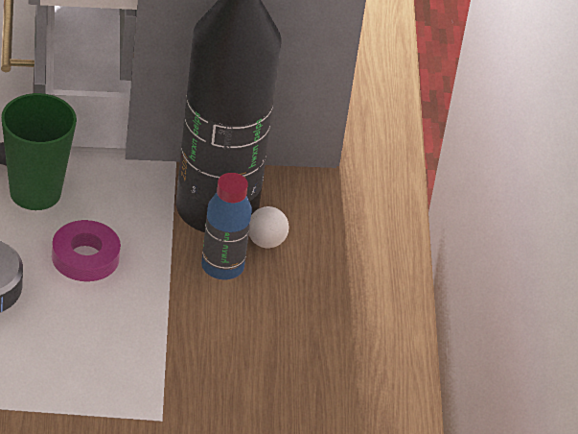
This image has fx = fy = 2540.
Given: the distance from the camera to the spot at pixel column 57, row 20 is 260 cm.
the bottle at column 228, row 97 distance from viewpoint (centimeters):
229
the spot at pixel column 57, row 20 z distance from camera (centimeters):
260
